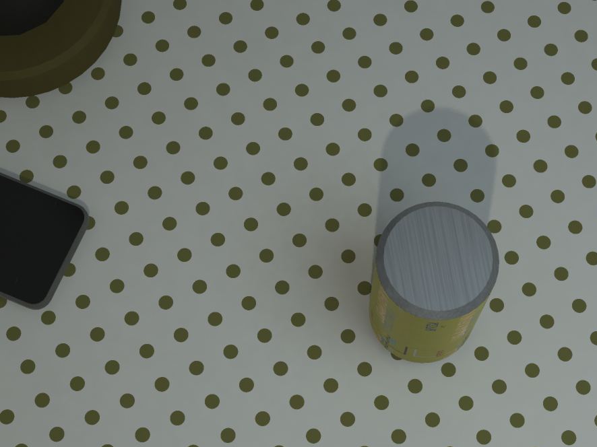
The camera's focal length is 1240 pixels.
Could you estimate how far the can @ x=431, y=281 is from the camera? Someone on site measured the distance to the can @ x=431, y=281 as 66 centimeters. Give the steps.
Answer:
Depth = 66.0 cm (given)
There's nothing to calculate: the depth is 66.0 cm.
